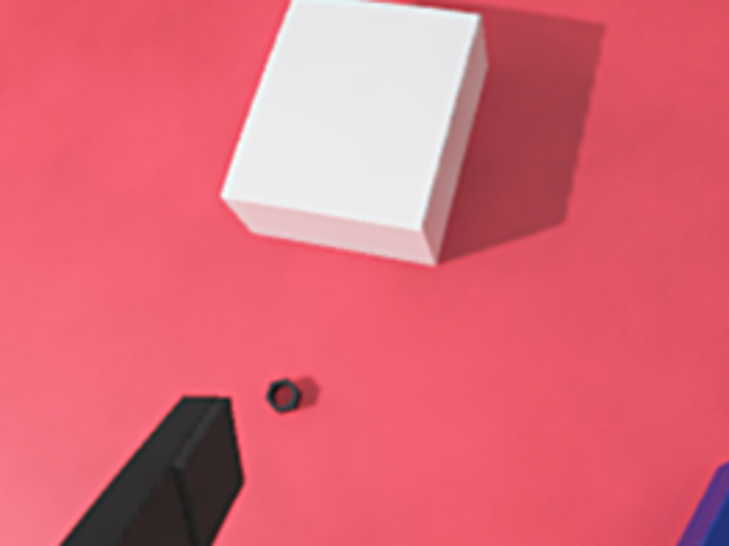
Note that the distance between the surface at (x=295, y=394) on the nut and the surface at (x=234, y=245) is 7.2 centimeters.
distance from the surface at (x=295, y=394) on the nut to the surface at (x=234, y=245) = 7.2 centimeters
